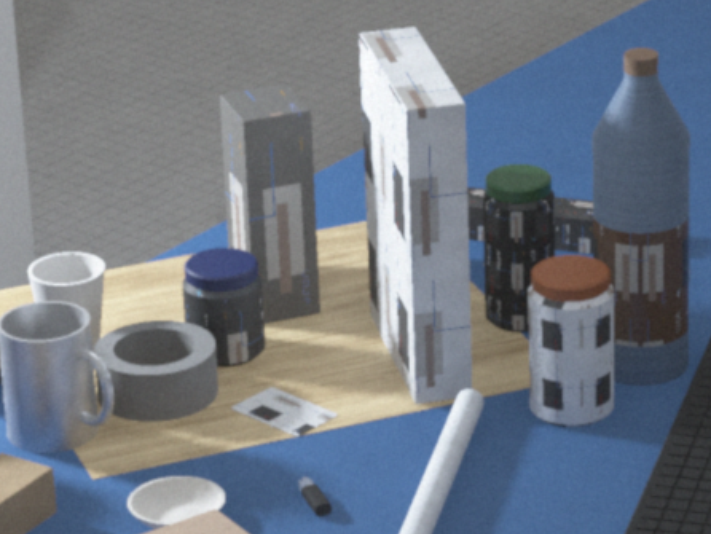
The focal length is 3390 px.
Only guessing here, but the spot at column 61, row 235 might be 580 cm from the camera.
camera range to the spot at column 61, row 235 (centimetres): 568
